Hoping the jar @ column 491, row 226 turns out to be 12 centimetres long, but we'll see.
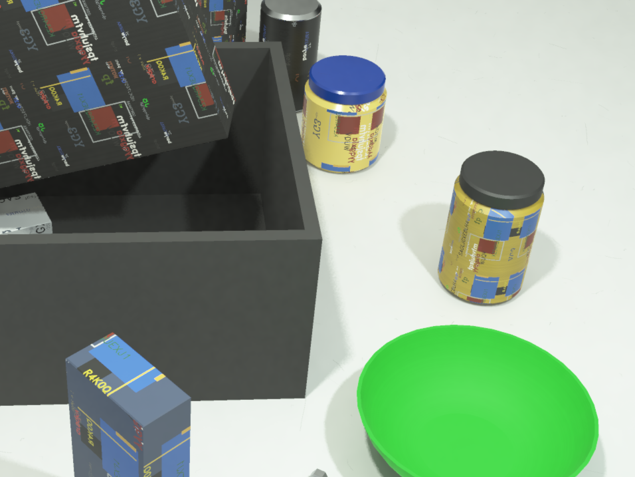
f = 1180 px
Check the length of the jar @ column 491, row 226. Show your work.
Distance ~ 106.7 cm
Edge pixels: (477, 303), (507, 151)
Span in pixels = sqrt((507 - 477)**2 + (303 - 151)**2) = 155 px
True span = distance * span in pixels / focal length = 106.7 * 155 / 1180 = 14.0 cm
